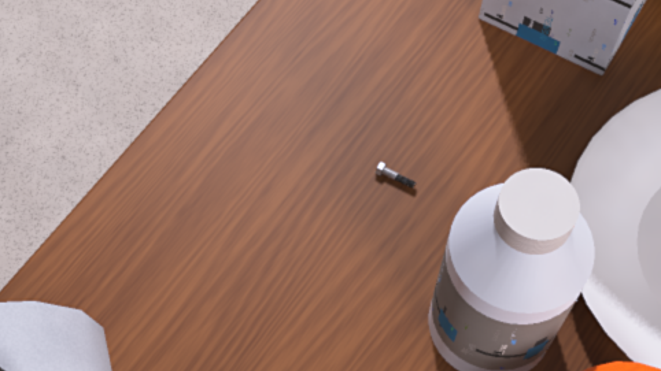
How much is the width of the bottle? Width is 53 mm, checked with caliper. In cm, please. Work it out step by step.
Actual size = 5.3 cm, as given
Answer: 5.3 cm
